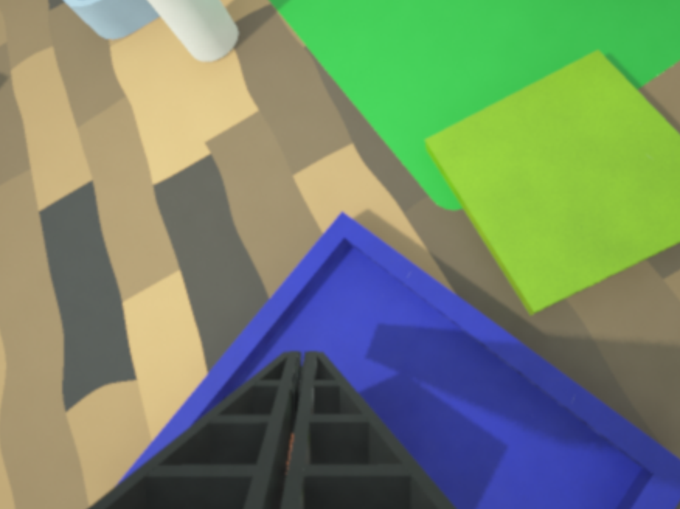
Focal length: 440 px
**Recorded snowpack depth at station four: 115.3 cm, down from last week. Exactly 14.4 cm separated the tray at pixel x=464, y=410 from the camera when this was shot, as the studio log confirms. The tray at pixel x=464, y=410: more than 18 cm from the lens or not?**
no

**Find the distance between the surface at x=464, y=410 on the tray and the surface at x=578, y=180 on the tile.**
Straight line: 8.4 cm.

